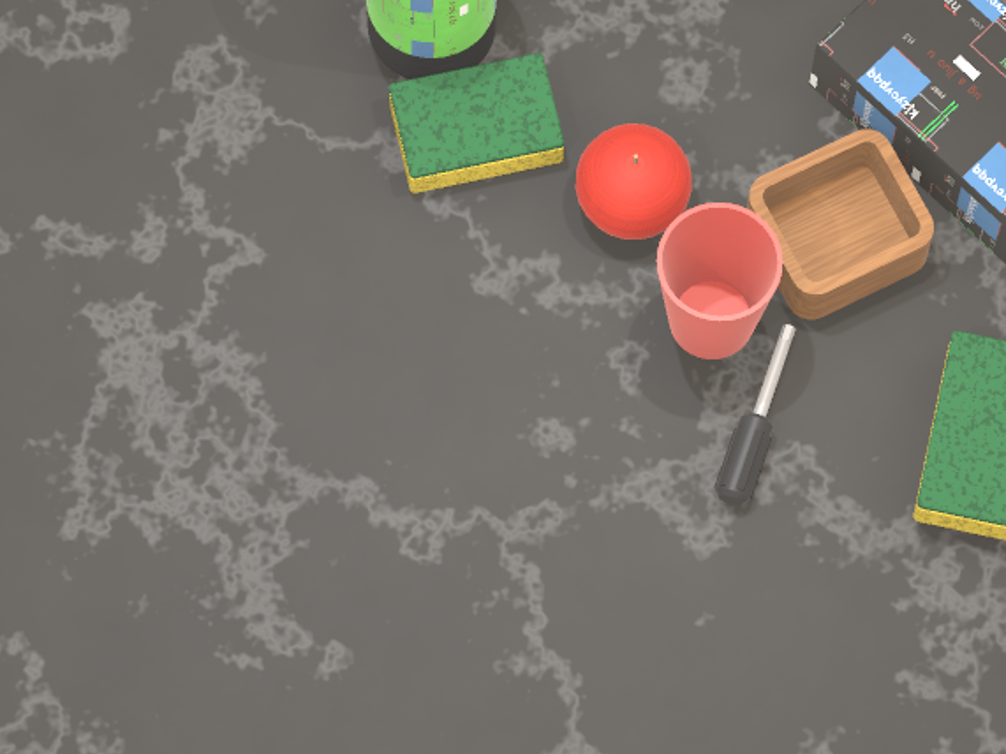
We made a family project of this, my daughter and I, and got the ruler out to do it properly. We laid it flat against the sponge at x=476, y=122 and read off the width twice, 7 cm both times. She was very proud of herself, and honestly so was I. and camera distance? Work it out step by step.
True size = 7.0 cm (your figure)
Edges: (398, 139), (554, 106)
Size in pixels = √((554 − 398)² + (139 − 106)²) = 159 px
Focal length ≈ 5080 px
Depth = focal length × true size ÷ size in pixels = 5080 × 7.0 ÷ 159 = 223.6 cm
